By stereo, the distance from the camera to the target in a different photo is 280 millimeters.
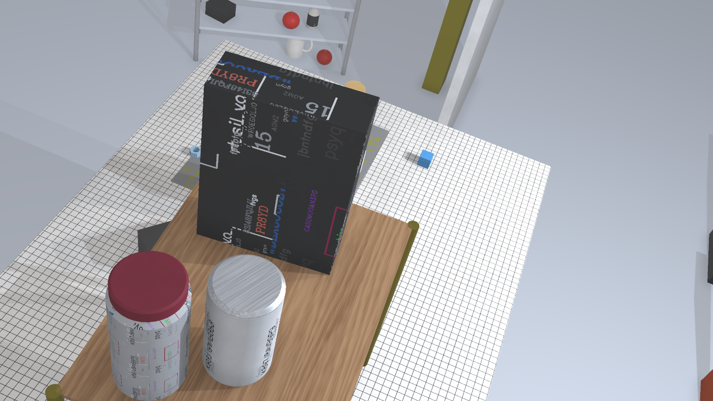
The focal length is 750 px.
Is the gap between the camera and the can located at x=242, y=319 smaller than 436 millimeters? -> nope
